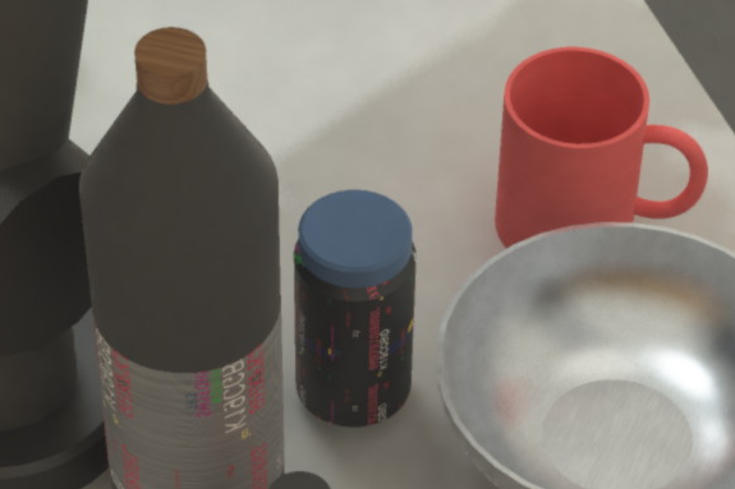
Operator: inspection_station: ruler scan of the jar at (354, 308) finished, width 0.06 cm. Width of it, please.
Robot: It looks closer to 0.06 m, so I'd double-check that 0.06 cm.
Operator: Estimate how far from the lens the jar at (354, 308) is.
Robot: It's about 1.27 m away.
